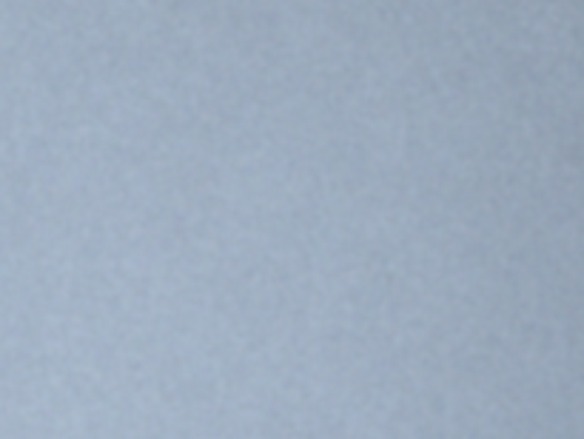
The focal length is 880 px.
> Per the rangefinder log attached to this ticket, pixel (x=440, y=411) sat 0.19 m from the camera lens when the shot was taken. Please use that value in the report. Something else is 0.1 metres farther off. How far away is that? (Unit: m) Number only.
0.29
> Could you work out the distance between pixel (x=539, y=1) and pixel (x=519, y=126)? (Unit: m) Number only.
0.024
